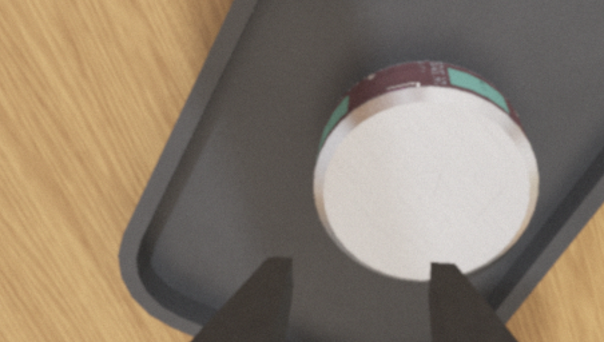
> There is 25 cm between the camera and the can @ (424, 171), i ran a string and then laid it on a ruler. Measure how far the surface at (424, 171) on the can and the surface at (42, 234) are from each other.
approximately 18.3 cm
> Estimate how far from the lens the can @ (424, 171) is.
25 cm
